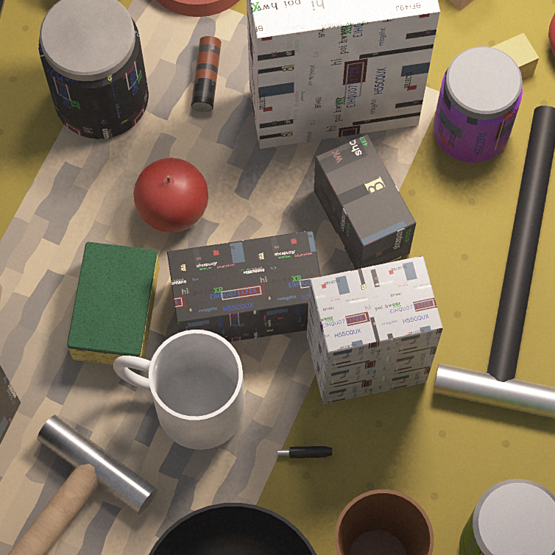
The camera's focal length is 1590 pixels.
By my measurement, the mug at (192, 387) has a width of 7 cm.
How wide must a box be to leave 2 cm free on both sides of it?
11 cm
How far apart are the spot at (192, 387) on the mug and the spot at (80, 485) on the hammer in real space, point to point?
approx. 11 cm
